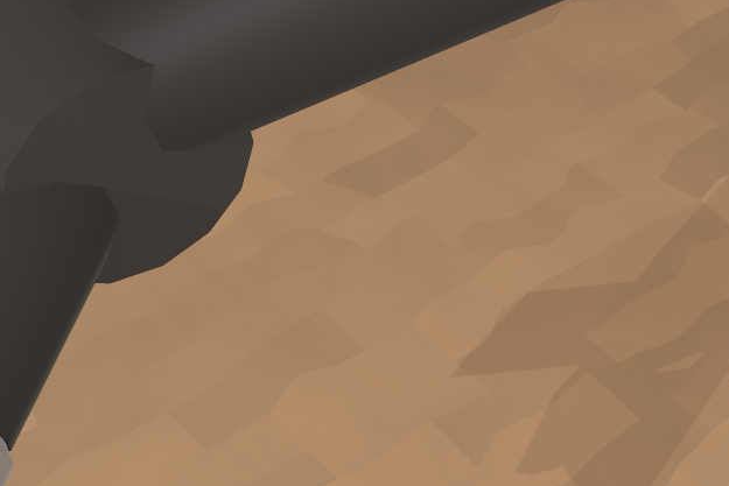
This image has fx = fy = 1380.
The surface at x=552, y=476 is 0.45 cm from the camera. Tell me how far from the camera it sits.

It looks closer to 0.45 metres, so I'd double-check that 0.45 cm.

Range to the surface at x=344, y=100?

0.584 metres

